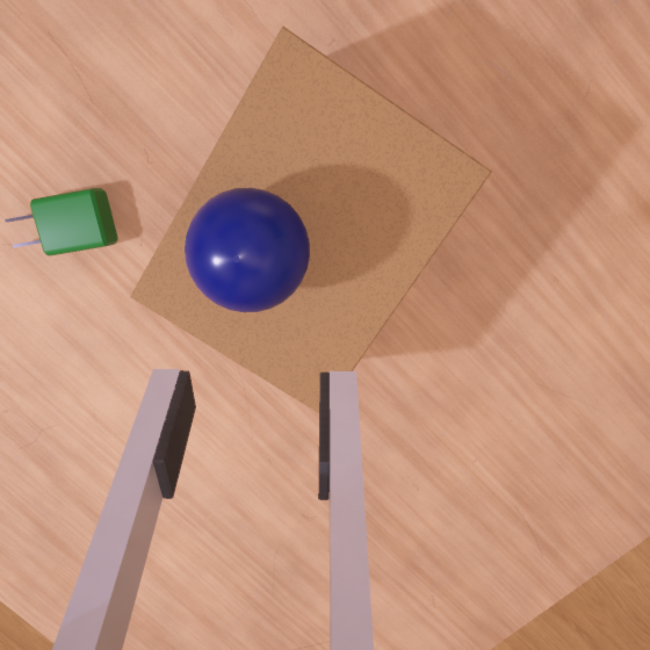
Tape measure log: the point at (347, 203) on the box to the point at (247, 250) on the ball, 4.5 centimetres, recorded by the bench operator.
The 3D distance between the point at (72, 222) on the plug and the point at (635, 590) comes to 128 centimetres.
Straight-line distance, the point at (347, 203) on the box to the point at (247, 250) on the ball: 4.5 centimetres.
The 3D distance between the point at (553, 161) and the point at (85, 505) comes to 26.5 centimetres.
